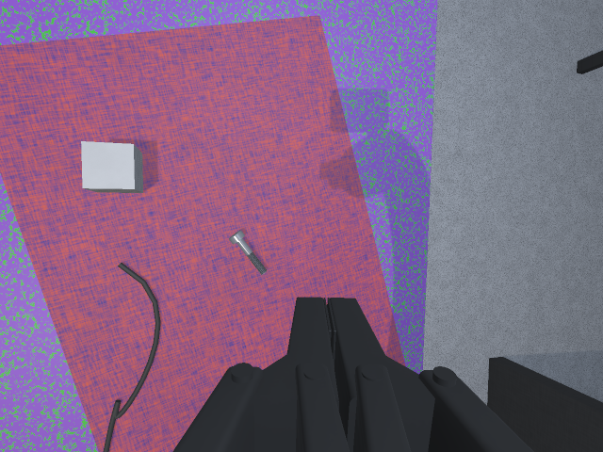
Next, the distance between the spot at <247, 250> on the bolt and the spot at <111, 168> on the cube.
About 6.8 inches.
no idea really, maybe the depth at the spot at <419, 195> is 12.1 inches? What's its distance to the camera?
About 19.1 inches.
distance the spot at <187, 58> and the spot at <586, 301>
About 80.4 inches.
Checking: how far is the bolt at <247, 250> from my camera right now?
About 15.5 inches.
